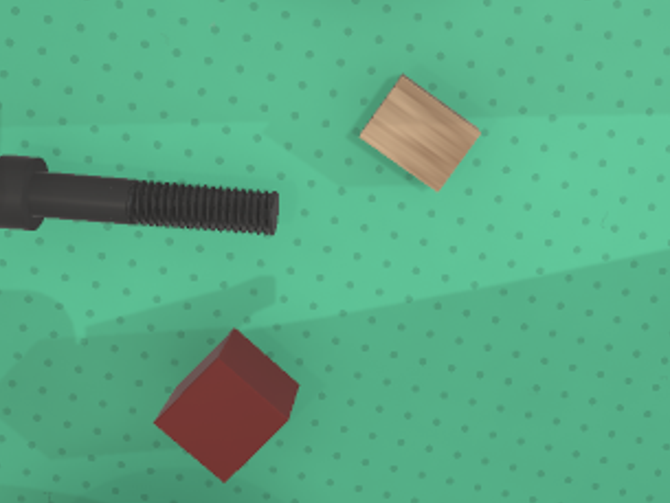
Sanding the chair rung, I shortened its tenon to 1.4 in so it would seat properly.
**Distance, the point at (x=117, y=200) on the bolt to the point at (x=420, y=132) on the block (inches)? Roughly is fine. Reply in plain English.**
About 5 in apart.

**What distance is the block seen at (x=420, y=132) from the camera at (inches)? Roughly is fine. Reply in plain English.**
15 in.

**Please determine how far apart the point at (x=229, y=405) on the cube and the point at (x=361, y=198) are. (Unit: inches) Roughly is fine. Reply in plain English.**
They're about 4 in apart.

